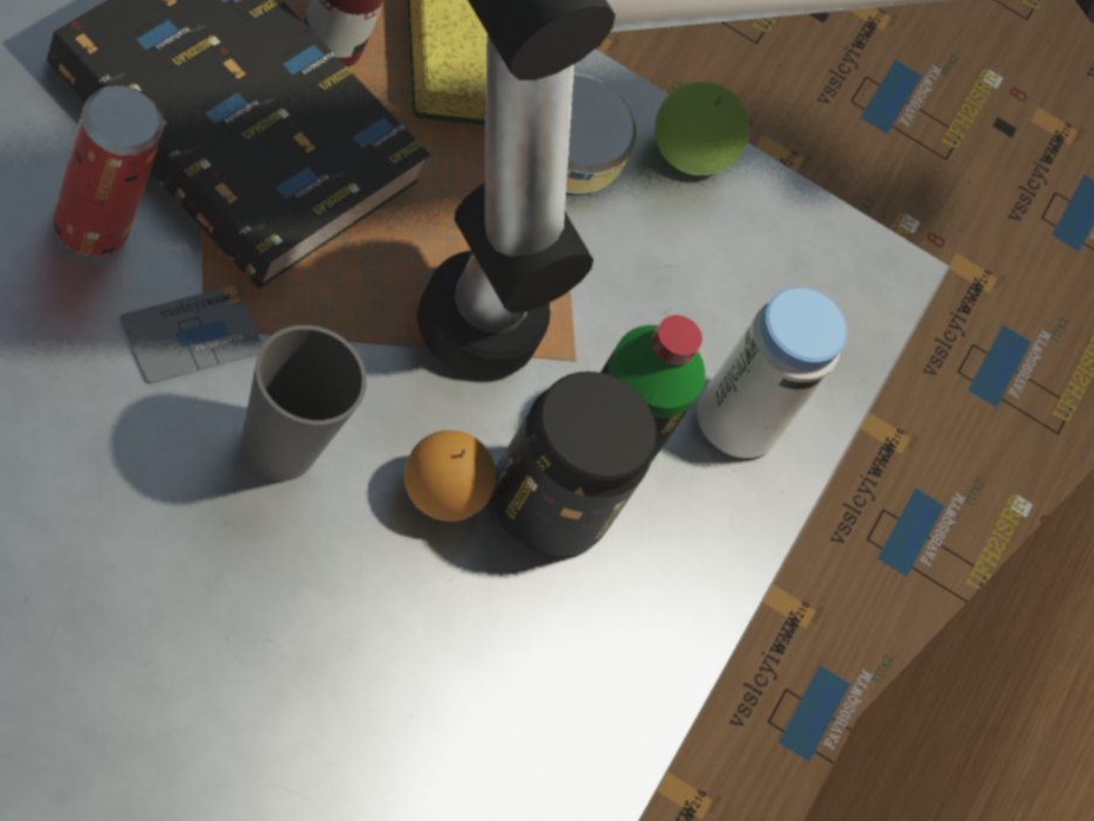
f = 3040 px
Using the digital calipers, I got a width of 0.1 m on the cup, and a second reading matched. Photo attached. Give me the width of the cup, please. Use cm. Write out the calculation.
Real size ≈ 10.0 cm (from the question)
Answer: 10.0 cm
